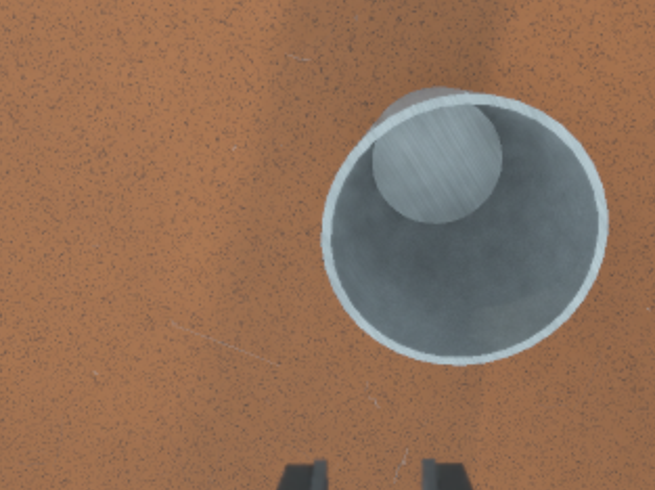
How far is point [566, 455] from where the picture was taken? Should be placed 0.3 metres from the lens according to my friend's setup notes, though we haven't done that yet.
It's about 0.389 metres away.
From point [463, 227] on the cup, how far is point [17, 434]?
Roughly 0.255 metres.
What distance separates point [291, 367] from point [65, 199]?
They're about 0.132 metres apart.
